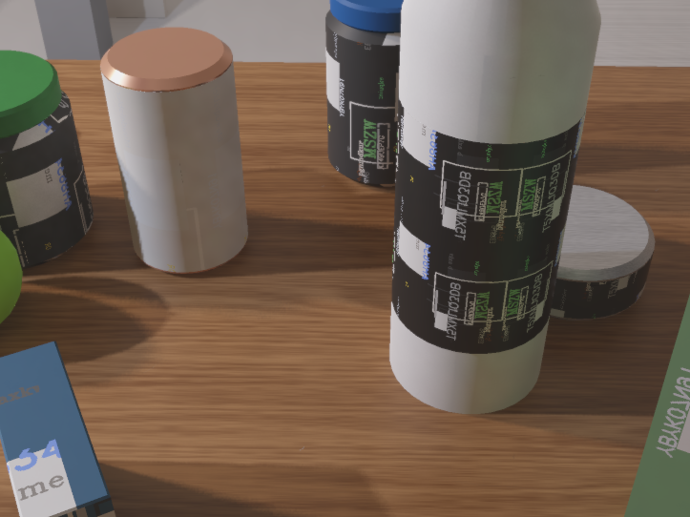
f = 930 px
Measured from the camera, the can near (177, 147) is 46.7 cm away.
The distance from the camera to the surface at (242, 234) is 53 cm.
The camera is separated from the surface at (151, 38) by 48.1 cm.
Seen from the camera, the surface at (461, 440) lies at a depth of 42.9 cm.
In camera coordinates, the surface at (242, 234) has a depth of 53 cm.
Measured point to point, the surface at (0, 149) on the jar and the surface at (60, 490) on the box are 22.2 cm apart.
